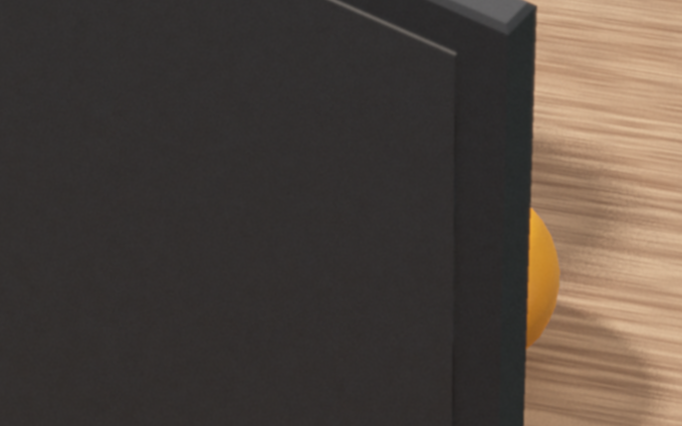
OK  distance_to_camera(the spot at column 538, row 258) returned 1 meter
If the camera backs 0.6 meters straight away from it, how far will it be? 1.6 meters
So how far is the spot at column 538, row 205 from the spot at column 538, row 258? 0.088 meters
